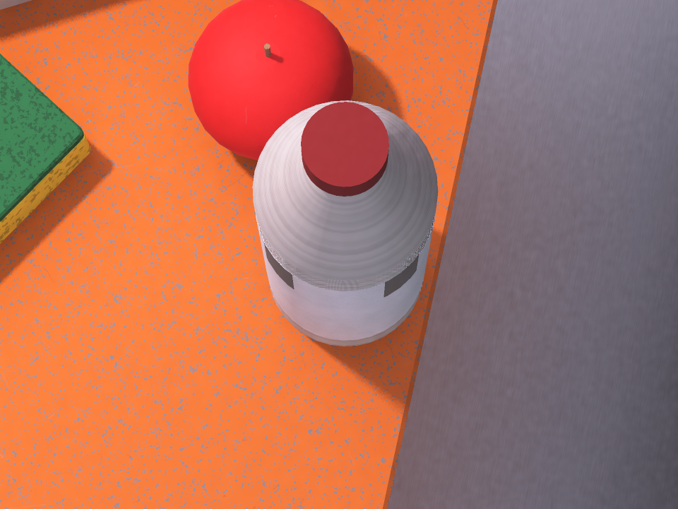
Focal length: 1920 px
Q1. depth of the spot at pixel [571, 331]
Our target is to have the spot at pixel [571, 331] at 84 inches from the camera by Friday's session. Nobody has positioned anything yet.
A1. Approx. 69.9 inches.

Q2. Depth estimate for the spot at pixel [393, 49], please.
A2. Approx. 34.3 inches.

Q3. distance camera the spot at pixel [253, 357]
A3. Approx. 33.1 inches.

